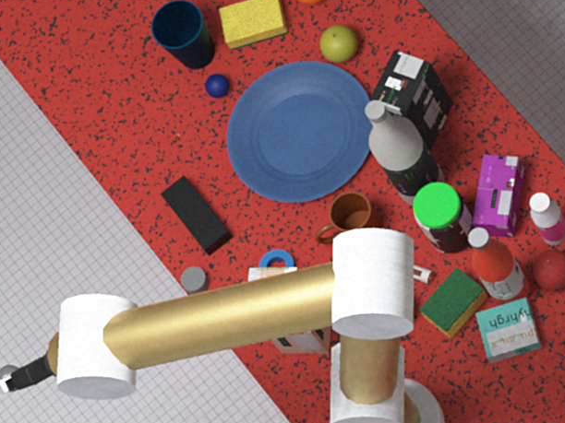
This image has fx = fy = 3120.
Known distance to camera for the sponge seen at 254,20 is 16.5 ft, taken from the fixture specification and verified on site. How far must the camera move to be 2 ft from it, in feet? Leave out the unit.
14.5
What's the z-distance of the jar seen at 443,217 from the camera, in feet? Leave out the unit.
15.5
